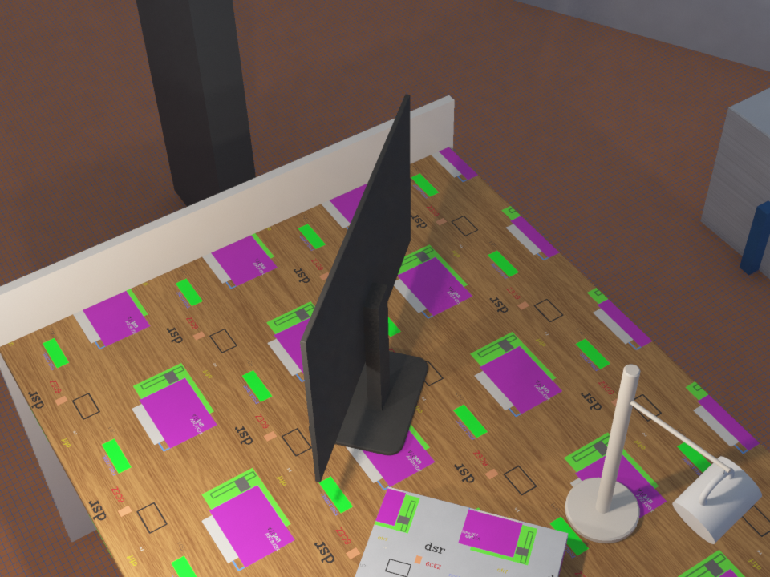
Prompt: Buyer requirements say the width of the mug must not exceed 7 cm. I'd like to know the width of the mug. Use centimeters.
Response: 8

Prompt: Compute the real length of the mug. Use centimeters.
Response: 11

